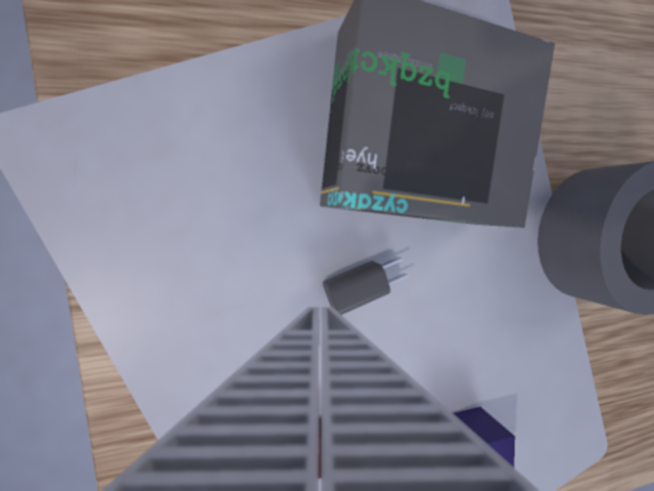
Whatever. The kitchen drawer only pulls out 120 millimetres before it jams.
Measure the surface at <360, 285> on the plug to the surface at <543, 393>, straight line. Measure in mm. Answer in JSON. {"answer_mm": 220}
